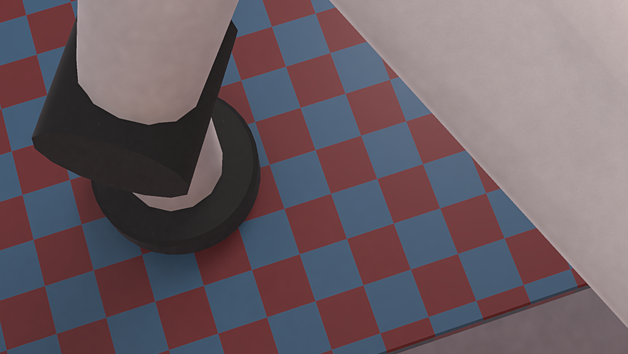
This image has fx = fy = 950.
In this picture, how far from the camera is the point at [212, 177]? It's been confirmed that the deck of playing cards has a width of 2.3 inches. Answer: 30 inches.
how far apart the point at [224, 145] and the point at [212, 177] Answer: 1.6 inches.
